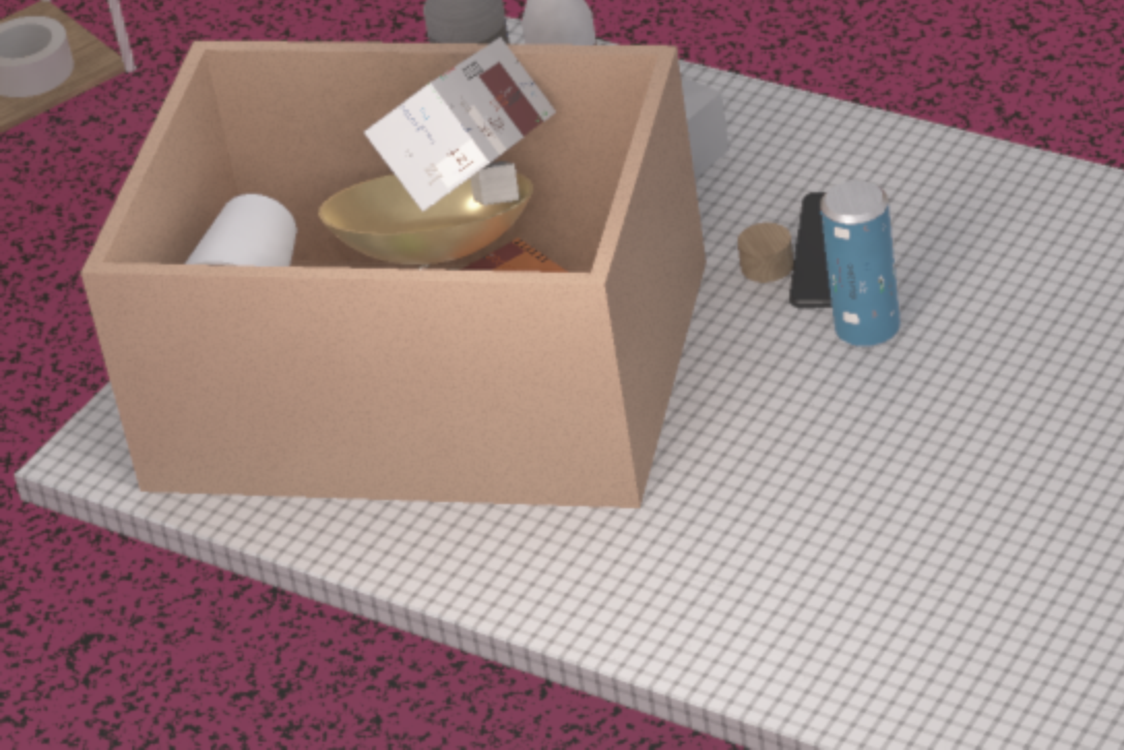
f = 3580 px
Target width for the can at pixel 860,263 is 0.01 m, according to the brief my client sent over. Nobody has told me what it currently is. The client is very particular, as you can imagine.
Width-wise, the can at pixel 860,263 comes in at 0.05 m.
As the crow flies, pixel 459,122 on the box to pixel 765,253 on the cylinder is 0.36 m.
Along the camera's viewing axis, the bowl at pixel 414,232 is 2.75 m out.
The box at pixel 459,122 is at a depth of 2.67 m.
